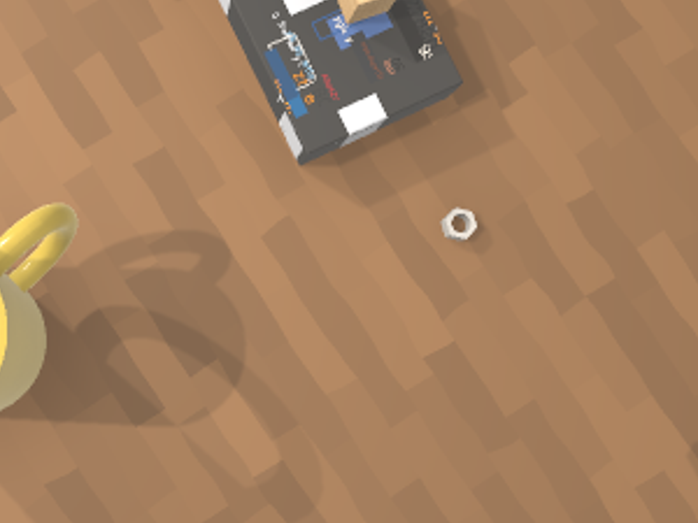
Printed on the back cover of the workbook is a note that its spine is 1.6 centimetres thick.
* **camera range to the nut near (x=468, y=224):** 40.7 centimetres
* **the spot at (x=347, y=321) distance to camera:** 39.3 centimetres
